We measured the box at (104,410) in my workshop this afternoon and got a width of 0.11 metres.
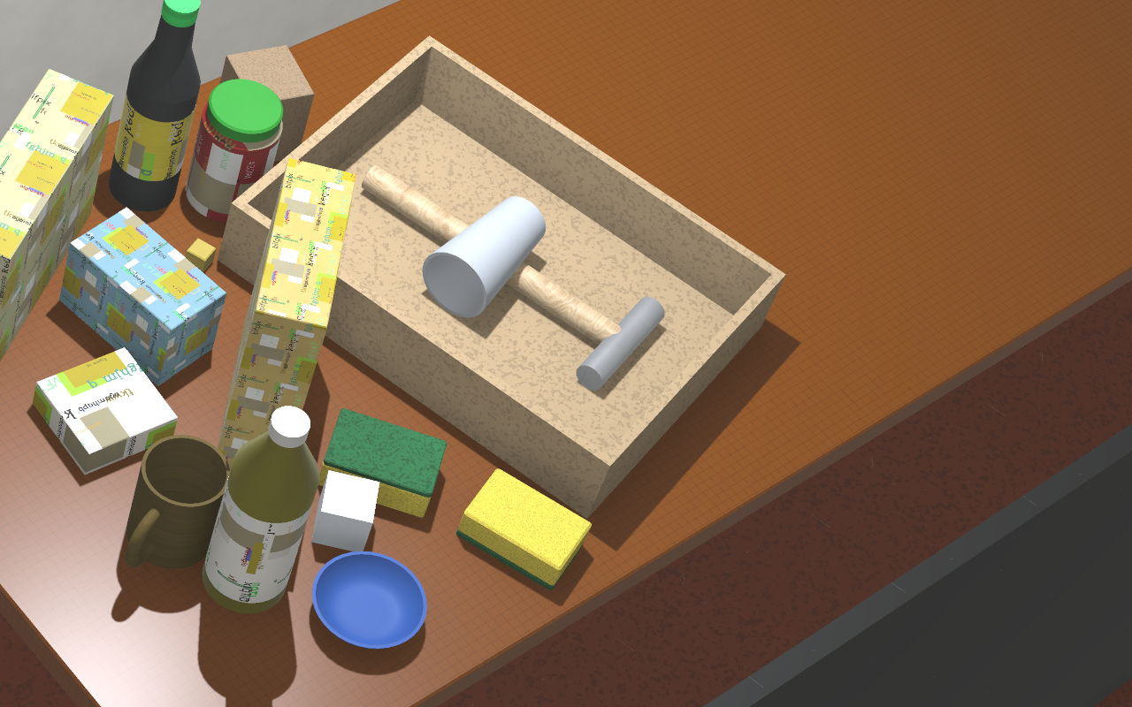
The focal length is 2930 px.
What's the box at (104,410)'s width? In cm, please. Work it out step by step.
True span ≈ 11.0 cm (from the question)
Answer: 11.0 cm
